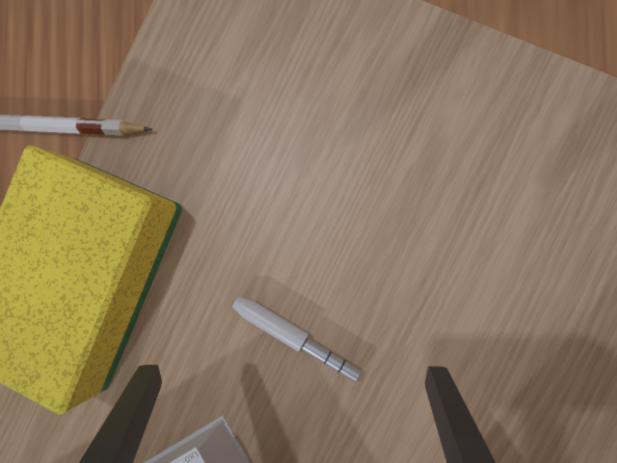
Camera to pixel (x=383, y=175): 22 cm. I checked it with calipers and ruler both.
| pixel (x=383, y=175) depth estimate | 22 cm. |
